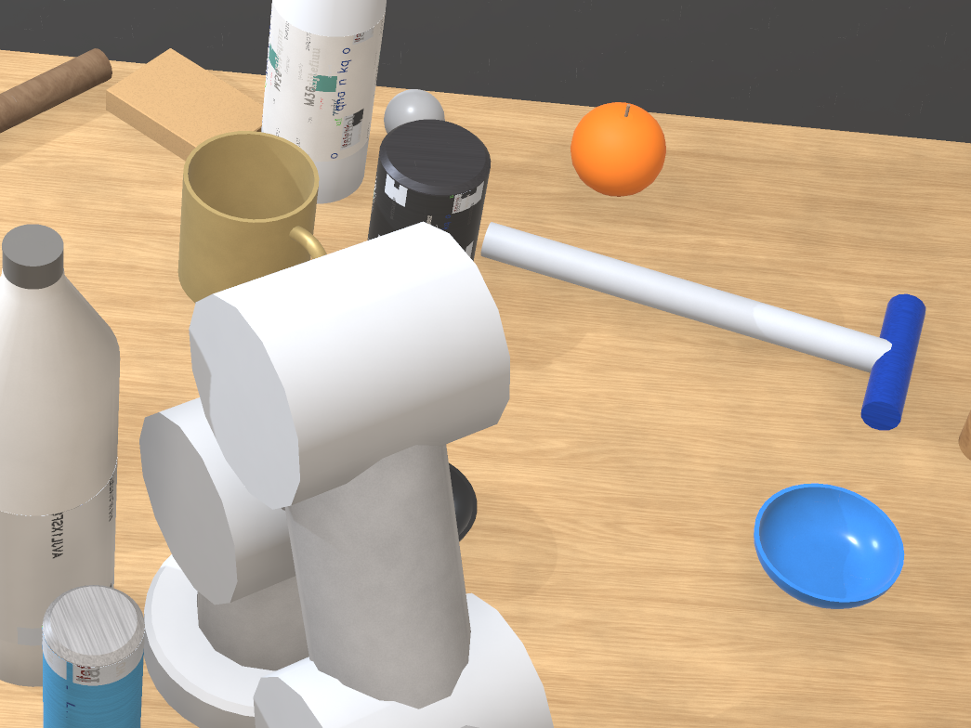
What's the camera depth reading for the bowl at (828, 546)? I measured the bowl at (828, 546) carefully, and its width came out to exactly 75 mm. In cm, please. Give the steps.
Real span = 7.5 cm (from the question)
Edge pixels: (754, 546), (902, 546)
Span in the image = 902 - 754 = 148 px
Focal length ~ 2340 px
Depth = focal length * real span / span in the image = 2340 * 7.5 / 148 = 118.6 cm
